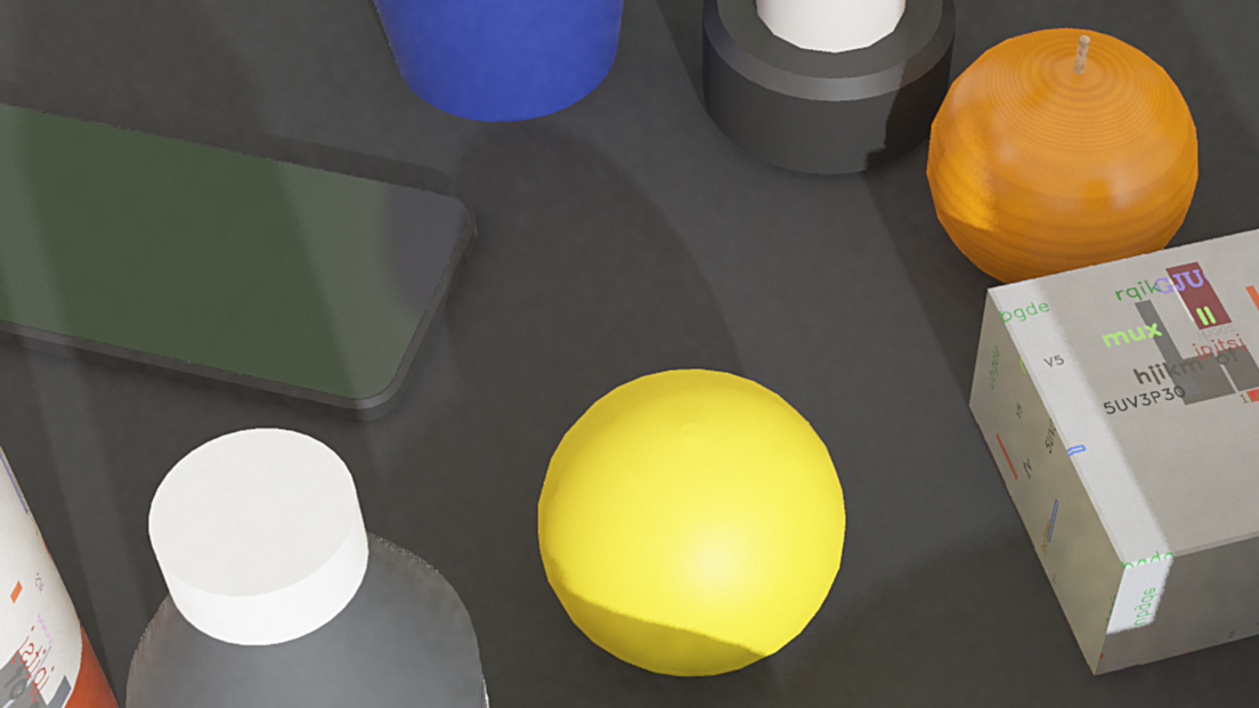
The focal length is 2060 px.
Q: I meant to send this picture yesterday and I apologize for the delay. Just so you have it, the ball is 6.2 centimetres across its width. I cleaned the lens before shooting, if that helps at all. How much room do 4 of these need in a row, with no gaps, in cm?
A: 24.8 centimeters
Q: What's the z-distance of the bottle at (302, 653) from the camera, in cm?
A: 29.5 centimeters
